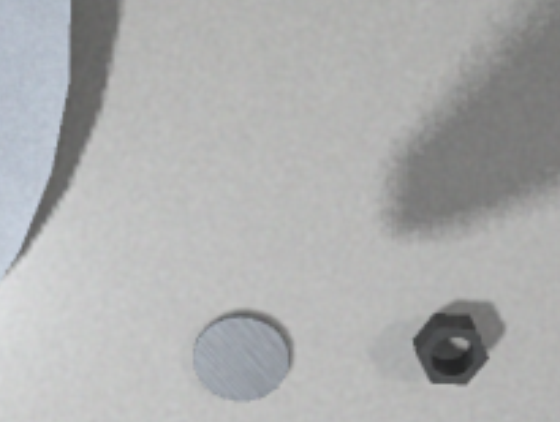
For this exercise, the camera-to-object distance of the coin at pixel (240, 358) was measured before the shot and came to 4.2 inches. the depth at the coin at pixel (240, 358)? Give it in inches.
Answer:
4.2 inches.
